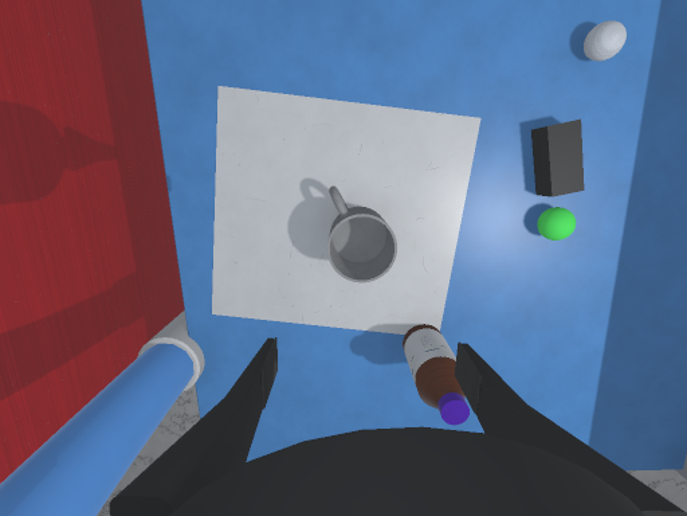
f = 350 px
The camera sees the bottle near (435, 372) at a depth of 40.2 cm.
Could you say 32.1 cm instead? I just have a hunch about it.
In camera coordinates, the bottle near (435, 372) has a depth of 40.2 cm.
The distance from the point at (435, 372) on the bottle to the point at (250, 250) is 28.5 cm.
